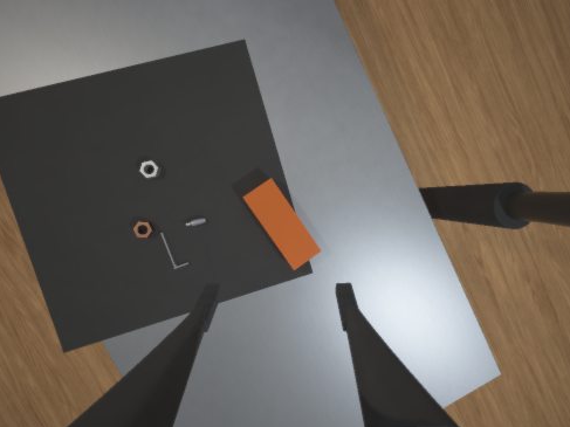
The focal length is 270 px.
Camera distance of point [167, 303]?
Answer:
About 47.8 cm.
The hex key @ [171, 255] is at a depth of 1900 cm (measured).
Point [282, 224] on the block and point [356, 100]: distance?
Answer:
About 26.3 cm.
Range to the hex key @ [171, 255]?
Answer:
It looks closer to 46.9 cm, so I'd double-check that 1900 cm.
